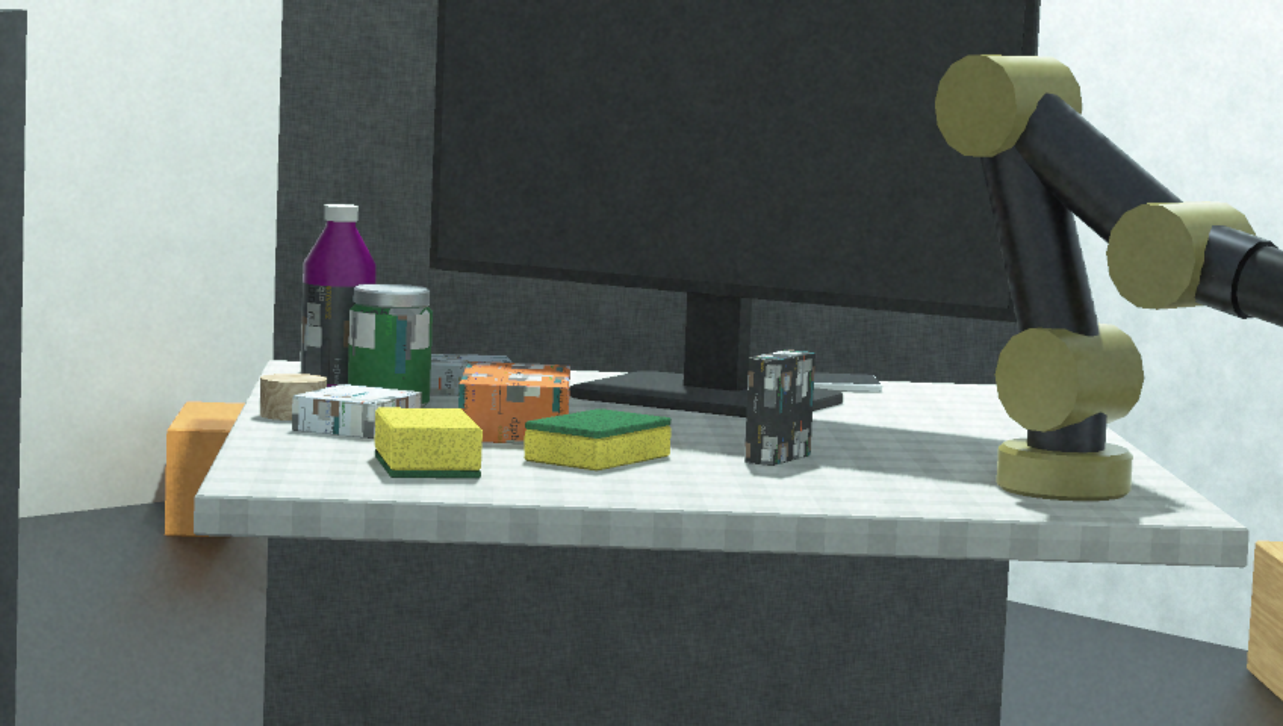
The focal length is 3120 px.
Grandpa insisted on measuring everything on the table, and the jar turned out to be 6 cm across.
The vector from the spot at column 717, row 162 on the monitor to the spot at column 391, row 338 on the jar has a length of 31 cm.
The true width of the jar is 6 cm.
